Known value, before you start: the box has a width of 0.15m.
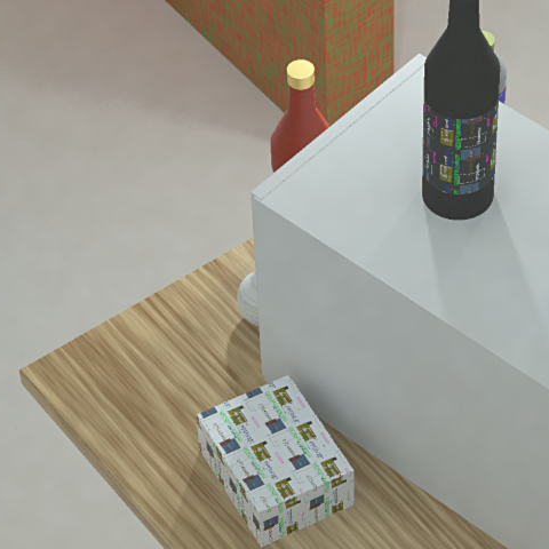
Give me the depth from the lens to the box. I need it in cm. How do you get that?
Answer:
Real size = 15.0 cm (from the question)
Edges: (225, 491), (324, 428)
Size in pixels = √((324 − 225)² + (491 − 428)²) = 117 px
Focal length ≈ 2400 px
Depth = focal length × real size / size in pixels = 2400 × 15.0 / 117 = 307.7 cm
